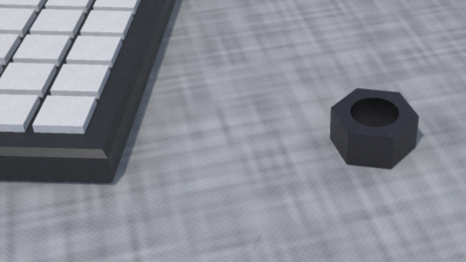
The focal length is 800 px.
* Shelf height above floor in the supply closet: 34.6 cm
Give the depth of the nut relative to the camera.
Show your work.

Real size: about 2.9 cm
Opposite edges: (330, 124), (416, 132)
Size in pixels = sqrt((416 - 330)^2 + (132 - 124)^2) = 86 px
Depth = focal length * real size / size in pixels = 800 * 2.9 / 86 = 27.0 cm
